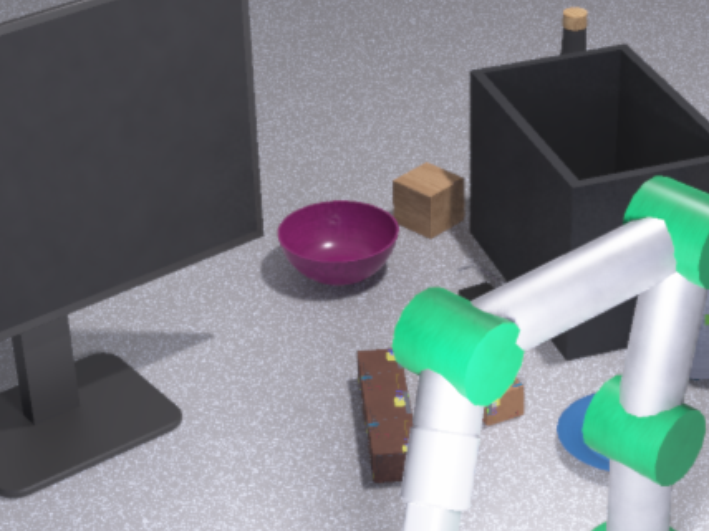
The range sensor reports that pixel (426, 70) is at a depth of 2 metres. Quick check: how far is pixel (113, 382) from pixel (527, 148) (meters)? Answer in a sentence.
I get 0.38 m.

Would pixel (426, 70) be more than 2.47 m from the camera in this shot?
No

